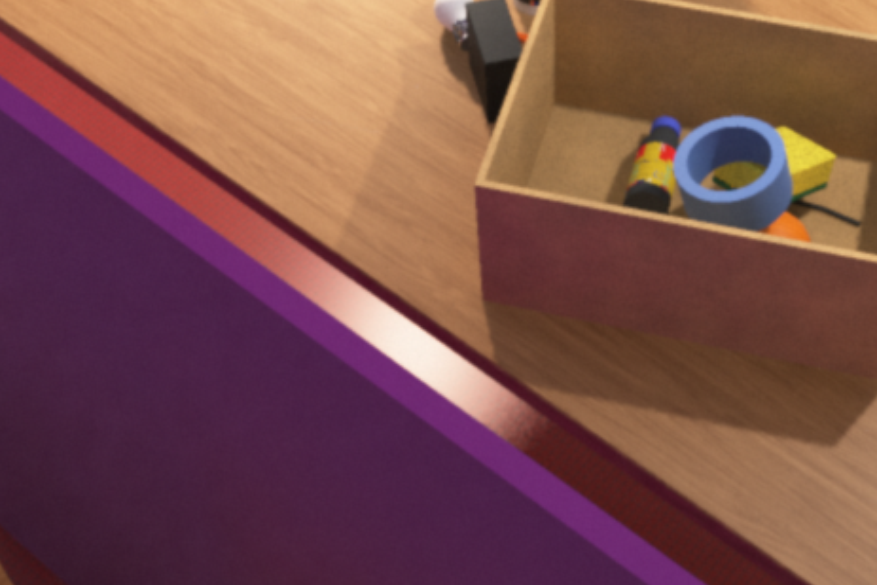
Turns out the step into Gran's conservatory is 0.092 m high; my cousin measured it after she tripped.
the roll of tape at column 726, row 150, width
around 0.1 m
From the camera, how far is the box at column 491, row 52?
around 1.58 m
